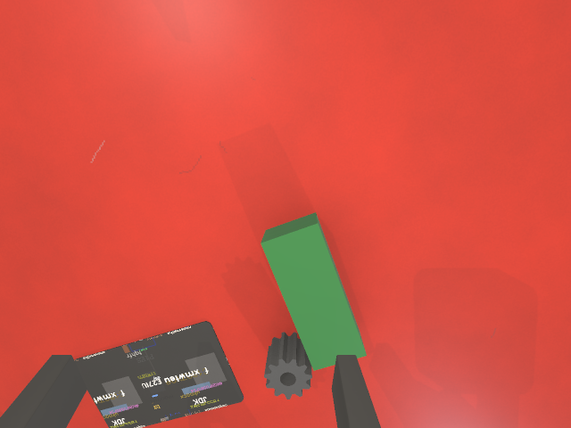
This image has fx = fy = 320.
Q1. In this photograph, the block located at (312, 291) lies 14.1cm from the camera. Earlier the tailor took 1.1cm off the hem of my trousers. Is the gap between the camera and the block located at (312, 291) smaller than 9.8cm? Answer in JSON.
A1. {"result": false}

